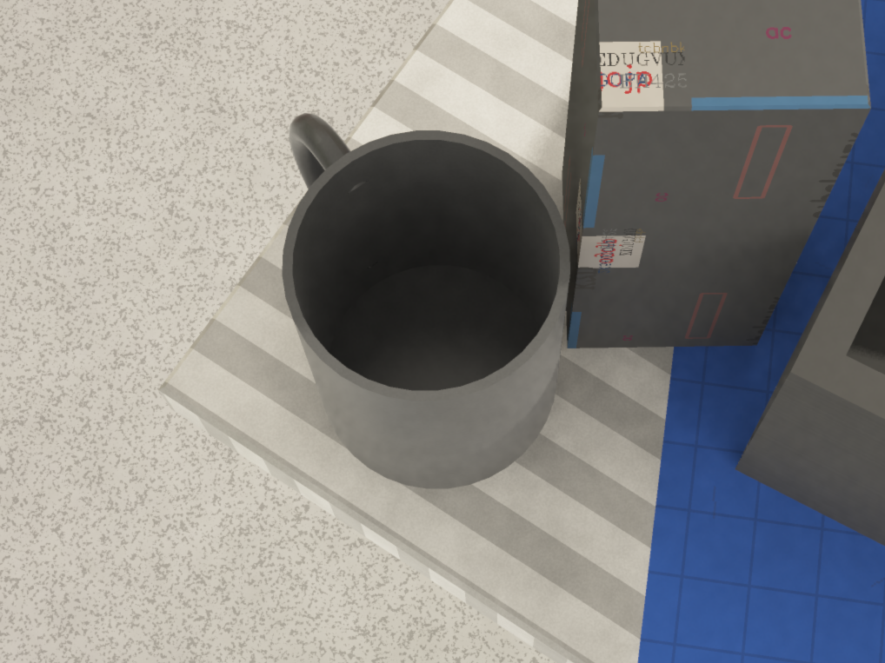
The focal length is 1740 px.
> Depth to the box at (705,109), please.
About 427 mm.
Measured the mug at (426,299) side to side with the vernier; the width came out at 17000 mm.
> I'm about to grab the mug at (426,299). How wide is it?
I think there's been a mix-up: it looks like 80 mm, not 17000 mm.
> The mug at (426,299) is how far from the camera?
About 615 mm.
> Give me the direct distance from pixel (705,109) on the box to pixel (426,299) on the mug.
About 210 mm.
